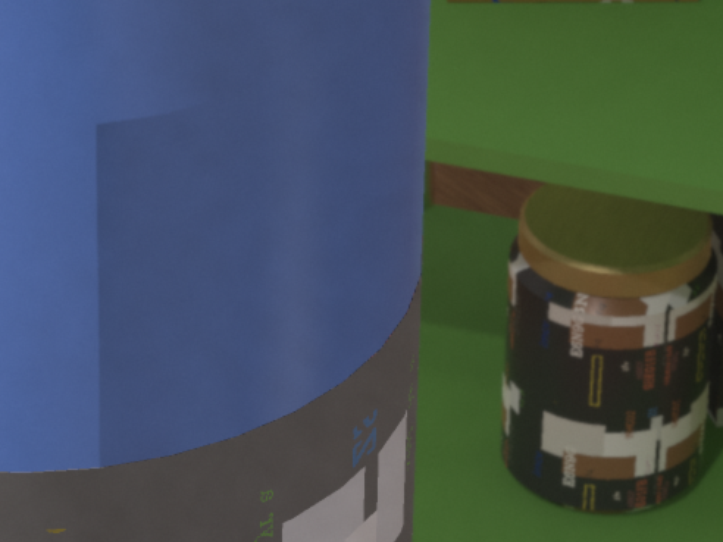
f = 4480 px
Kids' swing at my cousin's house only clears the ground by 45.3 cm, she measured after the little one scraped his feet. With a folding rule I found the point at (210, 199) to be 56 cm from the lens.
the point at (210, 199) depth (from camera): 56 cm
